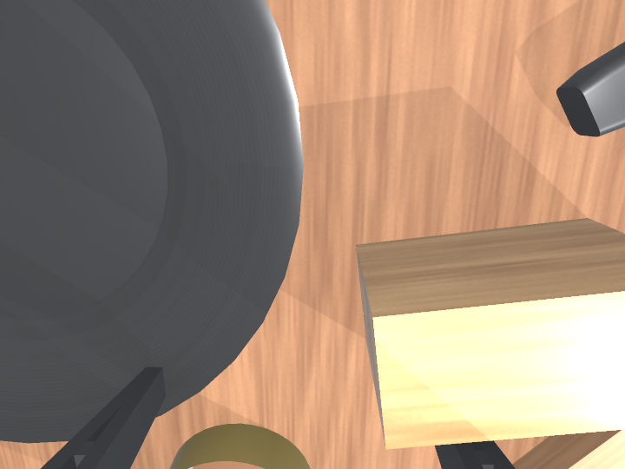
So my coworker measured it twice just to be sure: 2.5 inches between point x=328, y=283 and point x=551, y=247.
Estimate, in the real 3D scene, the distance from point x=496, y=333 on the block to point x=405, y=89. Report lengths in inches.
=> 2.7
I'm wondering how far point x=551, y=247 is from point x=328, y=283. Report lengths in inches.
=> 2.5
